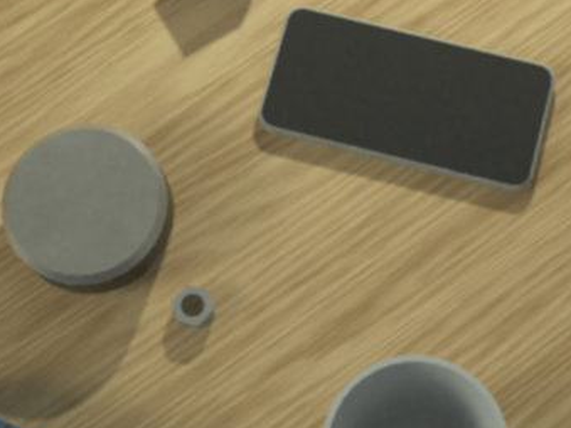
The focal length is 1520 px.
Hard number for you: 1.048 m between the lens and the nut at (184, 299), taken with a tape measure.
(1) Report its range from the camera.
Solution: It's 1.048 m away.
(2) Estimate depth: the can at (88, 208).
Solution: That's 1.029 m.
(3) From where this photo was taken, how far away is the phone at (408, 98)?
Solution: The depth is 1.07 m.
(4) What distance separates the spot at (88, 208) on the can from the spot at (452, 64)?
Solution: 0.274 m
